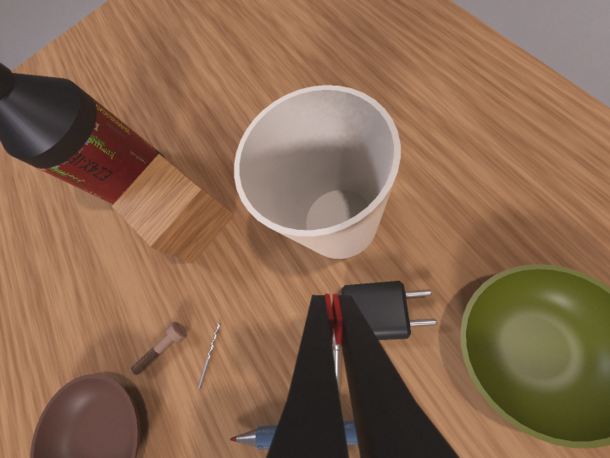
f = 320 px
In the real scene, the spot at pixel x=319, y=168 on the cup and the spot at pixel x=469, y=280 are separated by 13 centimetres, point to point.
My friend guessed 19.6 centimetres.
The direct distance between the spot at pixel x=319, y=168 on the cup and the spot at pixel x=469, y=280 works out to 13 centimetres.
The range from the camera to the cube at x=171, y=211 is 22.9 centimetres.
